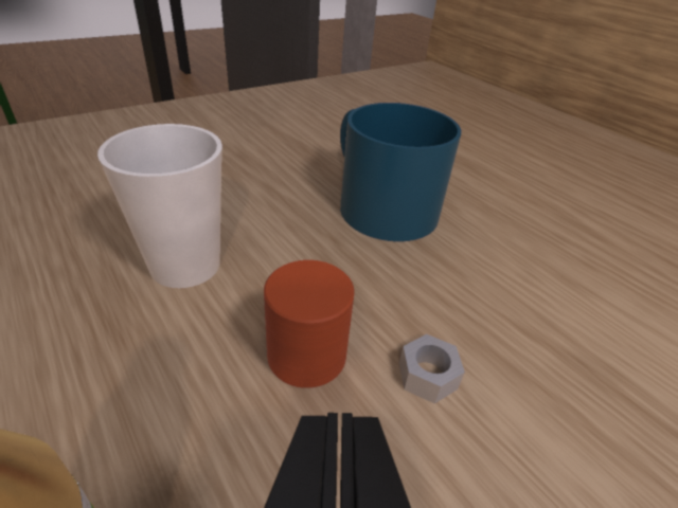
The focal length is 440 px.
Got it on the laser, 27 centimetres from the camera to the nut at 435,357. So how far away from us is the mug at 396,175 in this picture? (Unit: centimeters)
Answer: That's 33.2 cm.
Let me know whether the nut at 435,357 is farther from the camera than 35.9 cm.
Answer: no
